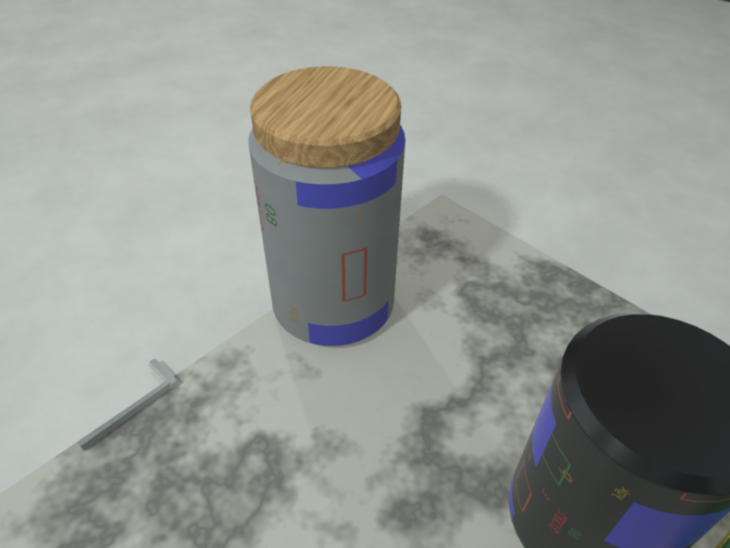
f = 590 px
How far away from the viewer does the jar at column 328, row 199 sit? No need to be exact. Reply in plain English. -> 11 inches, roughly.
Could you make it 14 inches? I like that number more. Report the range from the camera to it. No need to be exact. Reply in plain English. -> 11 inches from the camera.
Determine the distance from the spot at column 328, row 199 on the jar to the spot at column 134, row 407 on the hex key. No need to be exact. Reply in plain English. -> I get 6 inches.
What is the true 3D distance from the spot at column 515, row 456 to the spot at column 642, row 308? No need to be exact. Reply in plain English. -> 6 inches or so.
